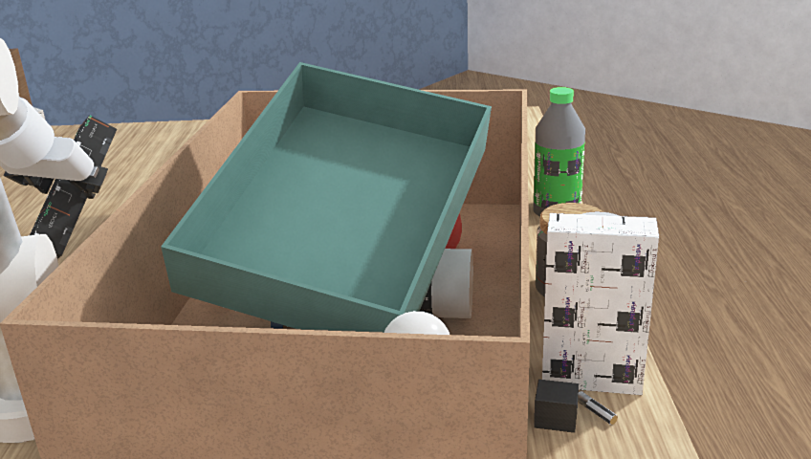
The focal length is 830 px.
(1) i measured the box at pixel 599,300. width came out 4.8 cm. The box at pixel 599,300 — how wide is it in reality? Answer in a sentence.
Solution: For the box at pixel 599,300, the width is 4.8 cm.
